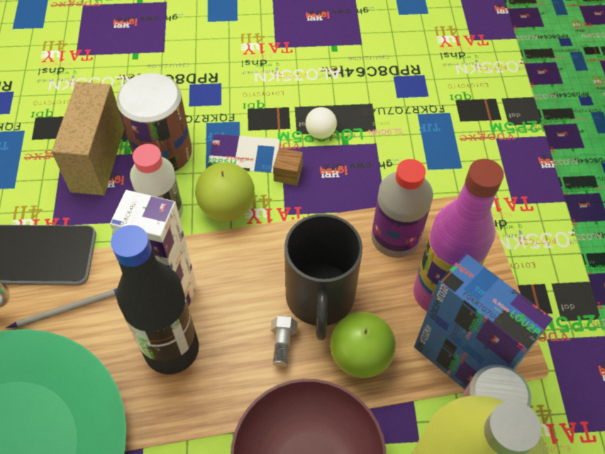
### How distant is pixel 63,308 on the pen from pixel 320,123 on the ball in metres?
0.377 meters

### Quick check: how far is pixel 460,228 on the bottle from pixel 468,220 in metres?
0.013 meters

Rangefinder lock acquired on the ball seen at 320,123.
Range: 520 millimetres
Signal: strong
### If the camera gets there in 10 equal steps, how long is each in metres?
0.052 meters

